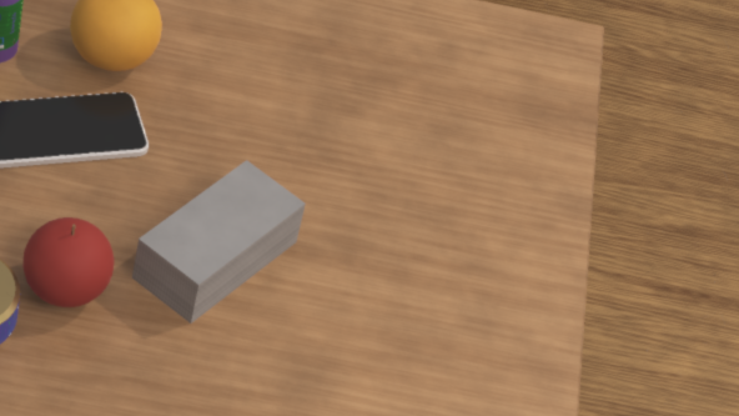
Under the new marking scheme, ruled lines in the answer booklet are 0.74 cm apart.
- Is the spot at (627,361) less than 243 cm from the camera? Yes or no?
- no
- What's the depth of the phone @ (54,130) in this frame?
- Around 213 cm.
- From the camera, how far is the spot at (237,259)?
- Roughly 203 cm.
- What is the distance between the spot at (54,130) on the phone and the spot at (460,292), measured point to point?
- Just about 36 cm.
